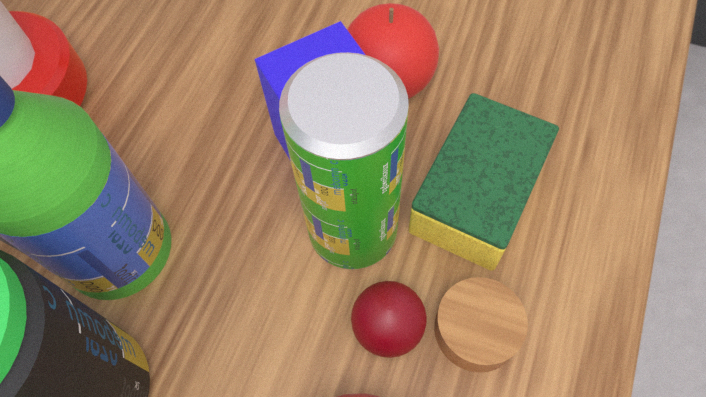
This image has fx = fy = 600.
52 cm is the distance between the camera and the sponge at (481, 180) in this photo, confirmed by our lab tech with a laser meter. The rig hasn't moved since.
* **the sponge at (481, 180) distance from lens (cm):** 52
